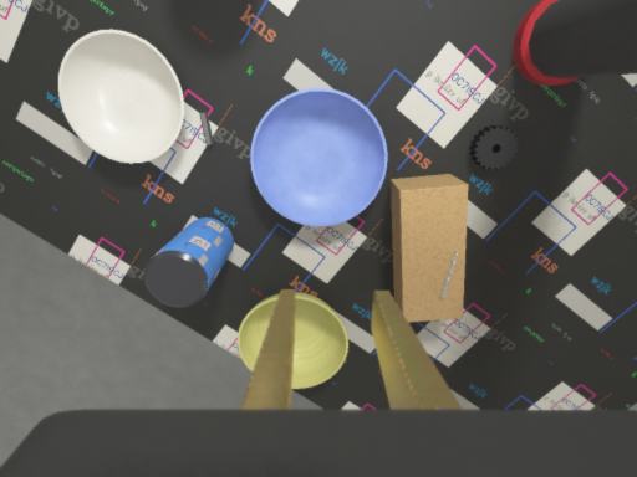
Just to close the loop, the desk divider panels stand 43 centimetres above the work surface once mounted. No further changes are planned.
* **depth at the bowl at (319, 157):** 45 centimetres
